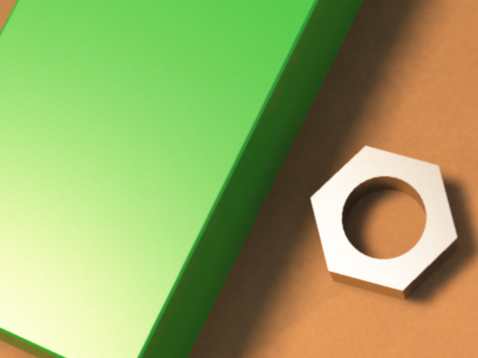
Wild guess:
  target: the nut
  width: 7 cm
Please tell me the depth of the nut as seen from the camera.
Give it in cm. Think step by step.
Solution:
Physical size ~ 1.9 cm
Endpoints: (321, 239), (448, 207)
Size in pixels = sqrt((448 - 321)**2 + (239 - 207)**2) = 131 px
Focal length ~ 2370 px
Distance from the camera = focal length * physical size / size in pixels = 2370 * 1.9 / 131 = 34.4 cm
